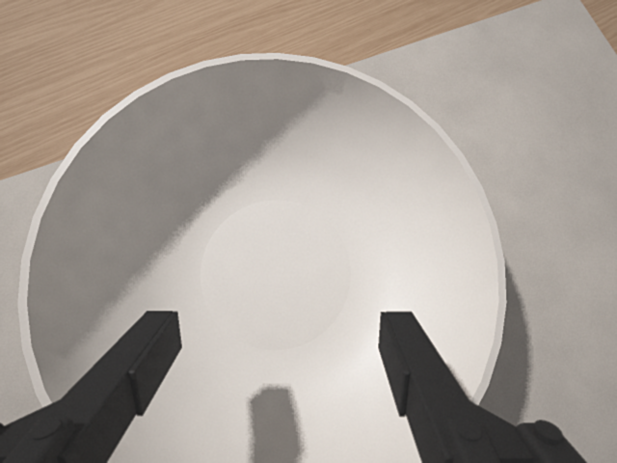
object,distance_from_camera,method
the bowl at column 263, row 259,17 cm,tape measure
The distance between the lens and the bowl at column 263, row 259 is 17 cm.
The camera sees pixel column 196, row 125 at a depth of 16.1 cm.
